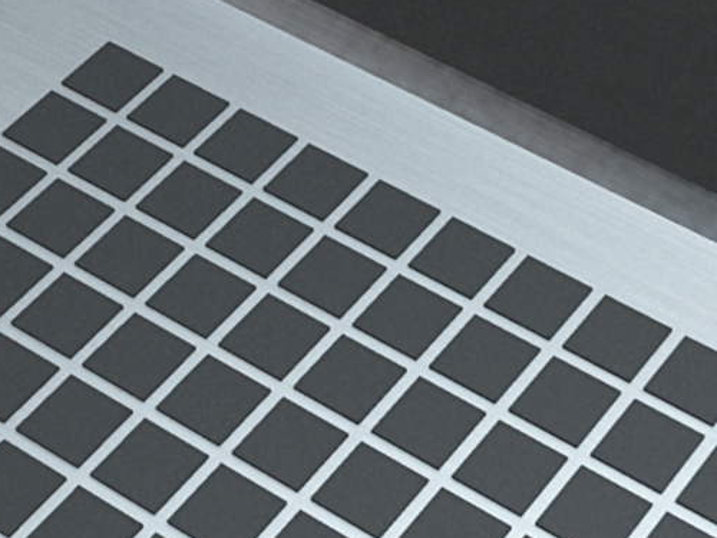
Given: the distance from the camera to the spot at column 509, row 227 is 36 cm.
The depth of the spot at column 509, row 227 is 36 cm.
